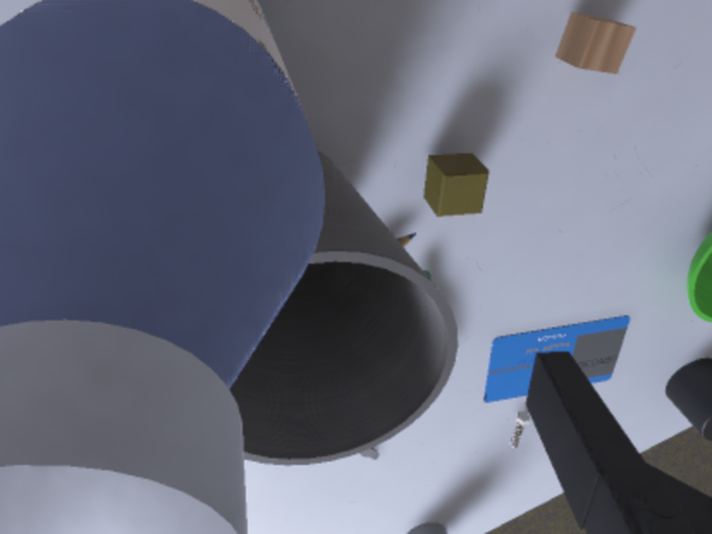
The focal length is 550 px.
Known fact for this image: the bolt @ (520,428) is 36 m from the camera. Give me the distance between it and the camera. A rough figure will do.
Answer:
I think there's been a mix-up: it looks like 36 cm, not 36 m.
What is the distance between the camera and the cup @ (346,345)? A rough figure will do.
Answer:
Approximately 21 cm.
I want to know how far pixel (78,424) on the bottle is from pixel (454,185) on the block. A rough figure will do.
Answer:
Approximately 21 cm.
